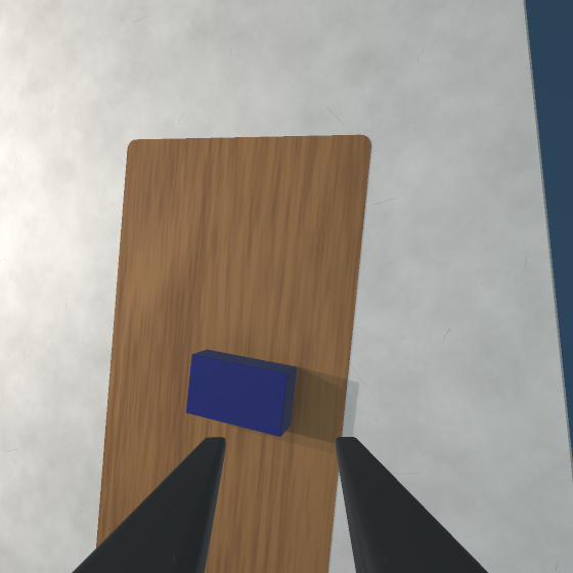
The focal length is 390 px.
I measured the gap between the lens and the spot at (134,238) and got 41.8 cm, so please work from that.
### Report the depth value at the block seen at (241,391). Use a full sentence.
The distance from the camera to the block seen at (241,391) is 34.6 cm.

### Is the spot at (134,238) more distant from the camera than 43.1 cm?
Nope

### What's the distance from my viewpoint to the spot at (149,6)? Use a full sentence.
The z-distance from the camera to the spot at (149,6) is 41.1 cm.

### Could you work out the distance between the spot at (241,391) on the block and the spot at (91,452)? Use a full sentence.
Measured in 3D, the distance from the spot at (241,391) on the block to the spot at (91,452) is 22.3 cm.

